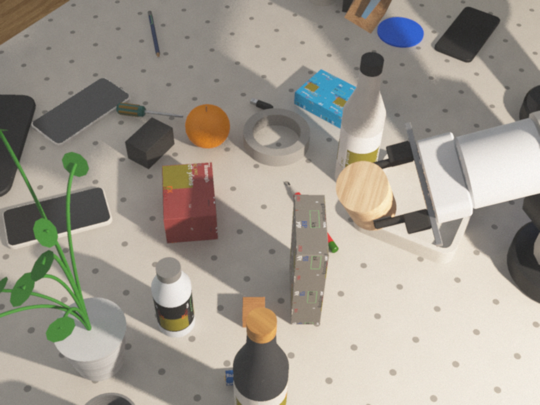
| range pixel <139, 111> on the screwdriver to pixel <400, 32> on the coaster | 0.51m. |
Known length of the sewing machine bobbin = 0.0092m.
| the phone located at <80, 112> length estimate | 0.16m. |
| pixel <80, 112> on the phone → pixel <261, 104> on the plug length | 0.3m. |
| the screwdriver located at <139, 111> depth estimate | 1.21m. |
